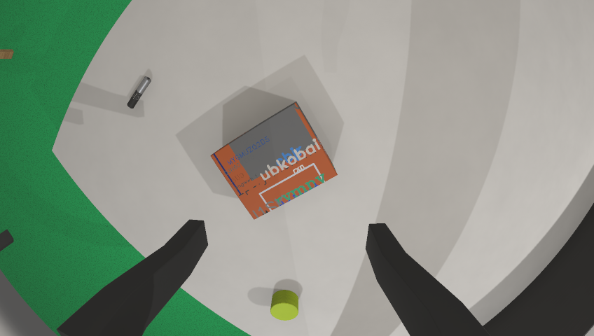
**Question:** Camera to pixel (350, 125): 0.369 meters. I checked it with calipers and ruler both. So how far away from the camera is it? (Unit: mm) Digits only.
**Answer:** 369

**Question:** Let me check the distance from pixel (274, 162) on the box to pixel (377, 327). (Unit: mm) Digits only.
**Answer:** 467

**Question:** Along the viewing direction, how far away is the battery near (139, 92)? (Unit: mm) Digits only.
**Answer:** 344

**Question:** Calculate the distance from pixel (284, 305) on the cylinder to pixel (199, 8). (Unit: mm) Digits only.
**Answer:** 524

